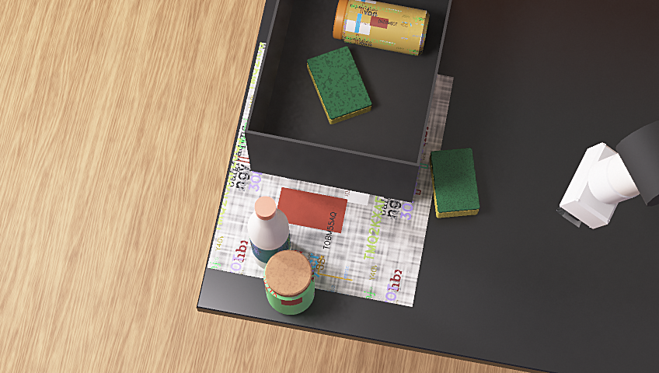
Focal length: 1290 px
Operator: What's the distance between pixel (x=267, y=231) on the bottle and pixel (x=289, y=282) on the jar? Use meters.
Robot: 0.09 m.
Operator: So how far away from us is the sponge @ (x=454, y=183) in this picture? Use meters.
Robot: 2 m.
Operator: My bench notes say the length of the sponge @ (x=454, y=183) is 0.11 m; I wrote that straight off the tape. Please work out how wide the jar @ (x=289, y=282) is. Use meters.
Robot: 0.08 m.
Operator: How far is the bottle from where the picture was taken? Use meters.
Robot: 1.9 m.
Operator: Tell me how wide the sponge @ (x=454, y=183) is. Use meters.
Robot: 0.07 m.
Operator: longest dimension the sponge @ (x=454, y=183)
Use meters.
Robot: 0.11 m.
